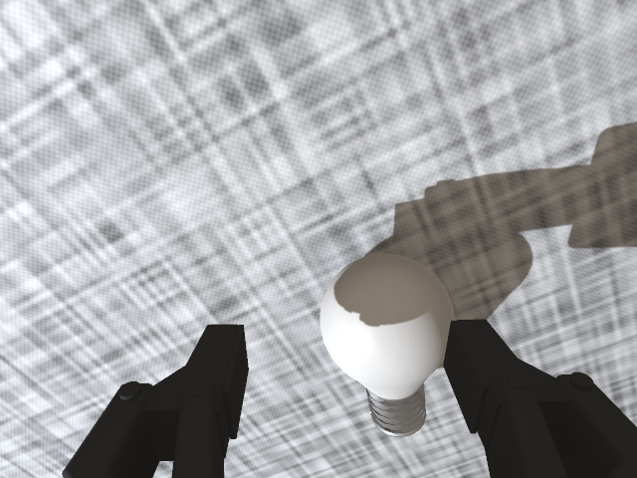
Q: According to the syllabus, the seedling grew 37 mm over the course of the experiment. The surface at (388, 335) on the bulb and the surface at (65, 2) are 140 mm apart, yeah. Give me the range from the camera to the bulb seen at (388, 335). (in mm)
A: That's 128 mm.
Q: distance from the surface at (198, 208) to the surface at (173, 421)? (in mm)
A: Straight line: 85 mm.
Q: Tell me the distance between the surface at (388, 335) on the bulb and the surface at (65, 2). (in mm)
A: I get 140 mm.
